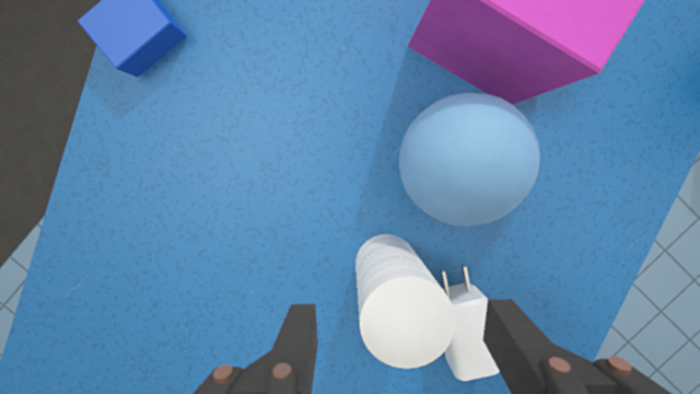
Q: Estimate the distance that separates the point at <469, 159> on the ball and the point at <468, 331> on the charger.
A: 10.4 centimetres.
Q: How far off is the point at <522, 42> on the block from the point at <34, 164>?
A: 138 centimetres.
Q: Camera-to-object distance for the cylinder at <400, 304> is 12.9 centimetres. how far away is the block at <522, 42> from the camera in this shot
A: 13.1 centimetres.
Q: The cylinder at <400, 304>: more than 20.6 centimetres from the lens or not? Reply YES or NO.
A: NO.
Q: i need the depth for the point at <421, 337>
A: 13 centimetres.
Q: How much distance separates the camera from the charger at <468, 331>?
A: 18.2 centimetres.
